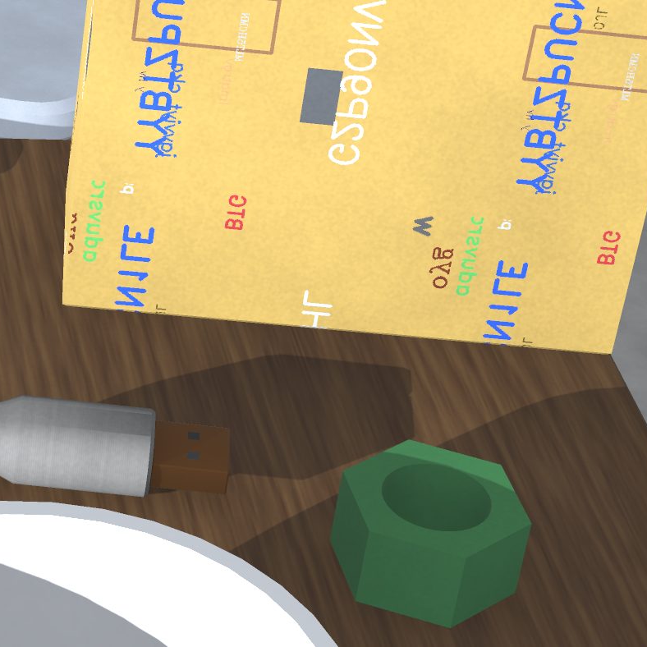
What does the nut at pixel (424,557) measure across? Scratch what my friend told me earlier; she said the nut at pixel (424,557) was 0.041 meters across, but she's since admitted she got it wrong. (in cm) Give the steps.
Depth ≈ 40.9 cm
Edge pixels: (336, 508), (522, 559)
Span in pixels = √((522 - 336)² + (559 - 508)²) = 193 px
Focal length ≈ 2710 px
Real span = depth · span in pixels / focal length = 40.9 · 193 / 2710 = 2.9 cm
